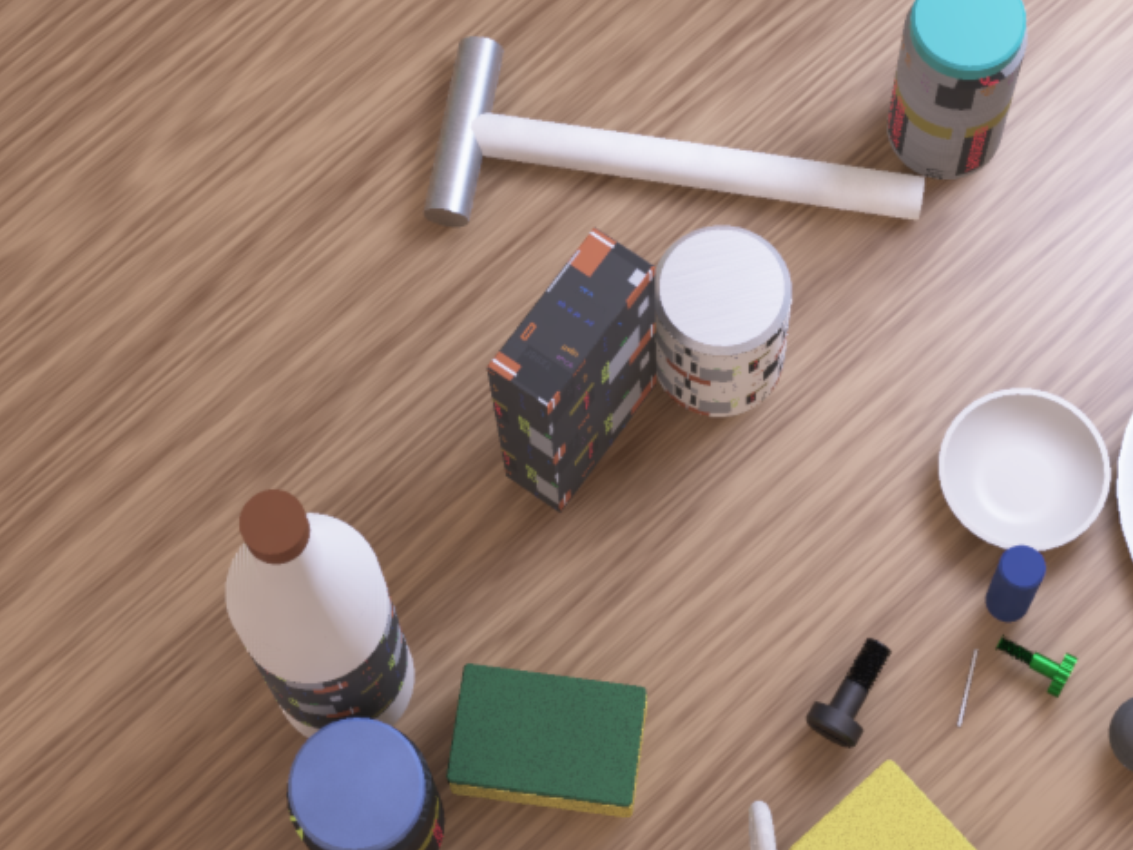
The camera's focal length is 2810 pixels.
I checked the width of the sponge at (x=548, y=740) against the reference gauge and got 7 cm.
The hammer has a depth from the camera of 165 cm.
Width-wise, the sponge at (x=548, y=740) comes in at 7 cm.
